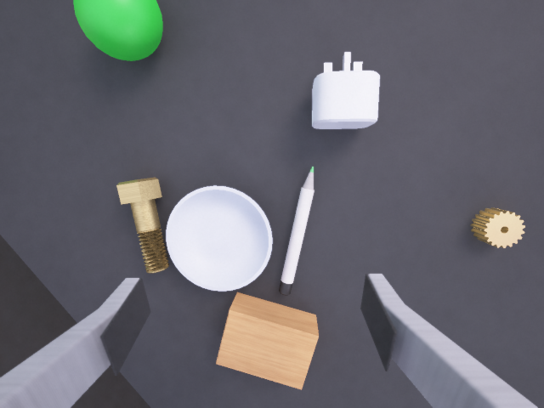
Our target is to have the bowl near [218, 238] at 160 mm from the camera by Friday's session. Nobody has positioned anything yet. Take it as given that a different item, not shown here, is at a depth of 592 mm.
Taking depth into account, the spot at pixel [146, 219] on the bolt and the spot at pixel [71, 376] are 143 mm apart.
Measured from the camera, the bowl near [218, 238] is 243 mm away.
